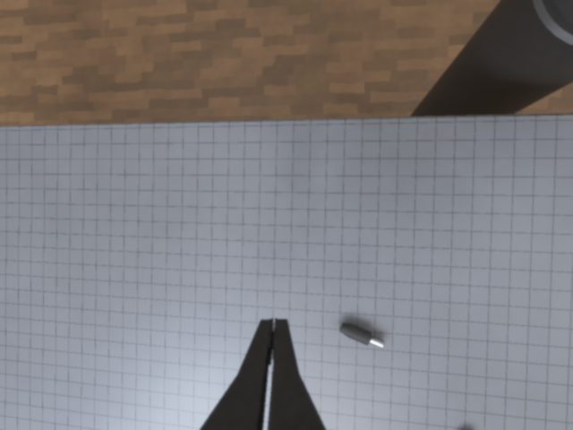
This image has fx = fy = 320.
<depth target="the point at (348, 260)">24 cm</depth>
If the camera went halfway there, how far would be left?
12 cm
